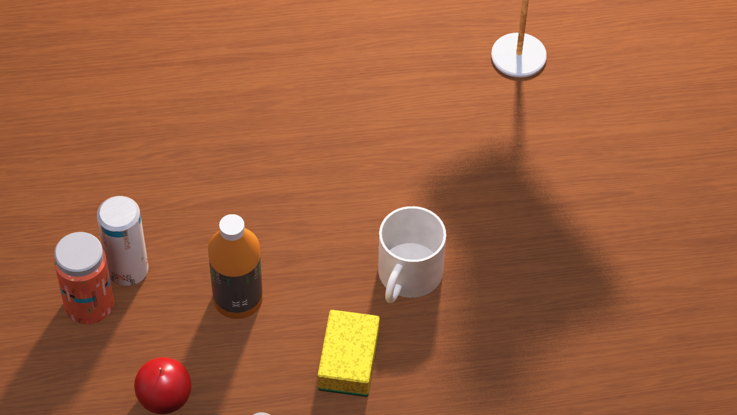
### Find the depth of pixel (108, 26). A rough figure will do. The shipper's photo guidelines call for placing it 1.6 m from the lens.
The z-distance from the camera to pixel (108, 26) is 2.7 m.

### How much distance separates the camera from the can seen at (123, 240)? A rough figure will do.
In camera coordinates, the can seen at (123, 240) has a depth of 2.3 m.

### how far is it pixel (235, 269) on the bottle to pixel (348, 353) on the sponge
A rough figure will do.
The direct distance between pixel (235, 269) on the bottle and pixel (348, 353) on the sponge works out to 0.2 m.

